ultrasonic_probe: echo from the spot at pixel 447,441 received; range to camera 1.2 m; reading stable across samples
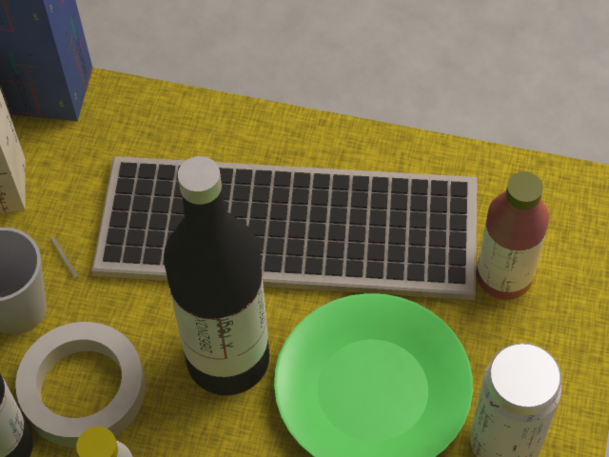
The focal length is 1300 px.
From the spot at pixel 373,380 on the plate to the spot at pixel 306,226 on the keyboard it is 0.18 m.
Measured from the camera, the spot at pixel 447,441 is 1.2 m away.
